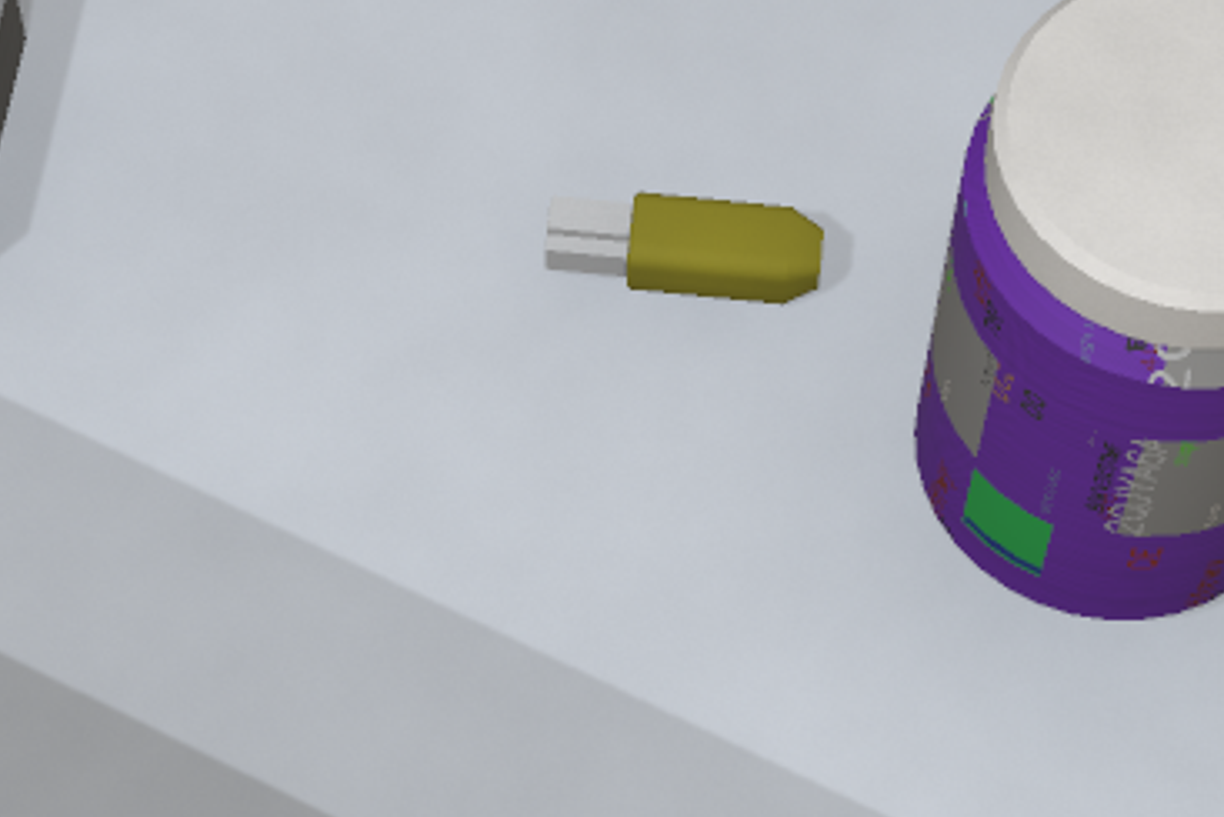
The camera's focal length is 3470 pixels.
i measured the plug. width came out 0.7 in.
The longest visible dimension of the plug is 2 in.
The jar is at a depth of 21.1 in.
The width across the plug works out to 0.7 in.
